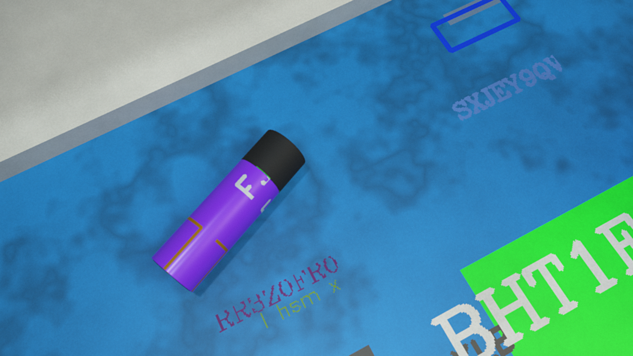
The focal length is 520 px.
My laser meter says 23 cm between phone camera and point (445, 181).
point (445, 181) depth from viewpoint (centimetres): 23
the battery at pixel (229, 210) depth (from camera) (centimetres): 21
